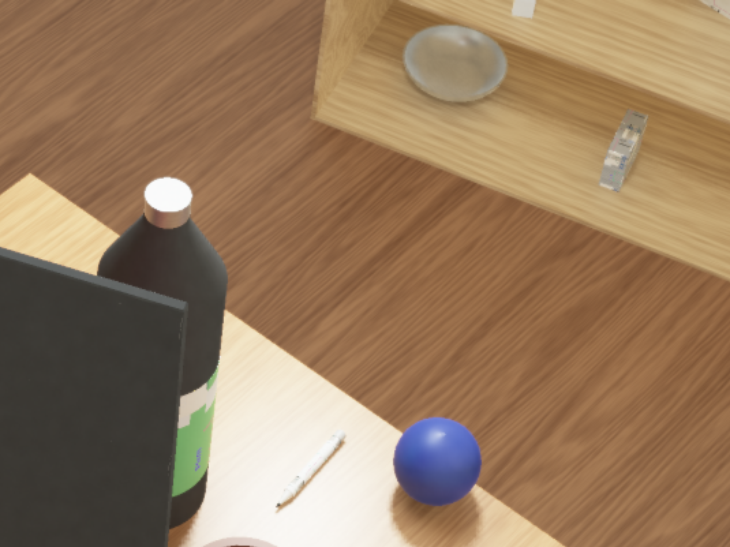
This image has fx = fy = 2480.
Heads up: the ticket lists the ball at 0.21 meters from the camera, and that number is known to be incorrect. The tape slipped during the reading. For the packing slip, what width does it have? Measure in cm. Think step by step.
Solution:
Distance from the camera ≈ 182.4 cm
Edge pixels: (406, 431), (467, 492)
Apparent size = sqrt((467 - 406)^2 + (492 - 431)^2) = 86 px
Physical size = distance from the camera * apparent size / focal length = 182.4 * 86 / 2480 = 6.3 cm
